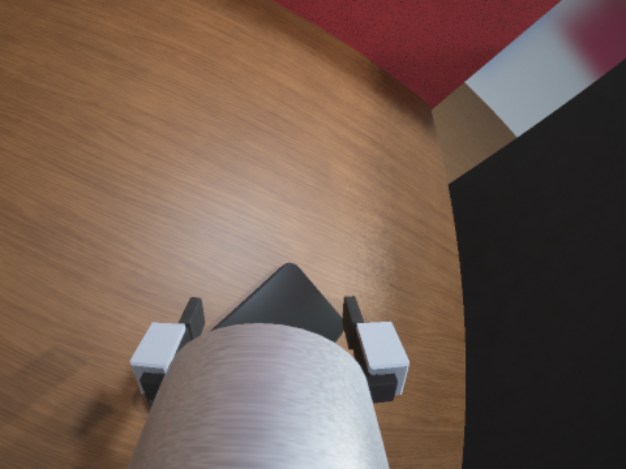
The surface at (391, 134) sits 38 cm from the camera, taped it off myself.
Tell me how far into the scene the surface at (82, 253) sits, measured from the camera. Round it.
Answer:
15 cm
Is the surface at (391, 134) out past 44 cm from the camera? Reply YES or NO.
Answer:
NO
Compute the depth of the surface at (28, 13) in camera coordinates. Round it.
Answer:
17 cm
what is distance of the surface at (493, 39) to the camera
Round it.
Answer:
39 cm
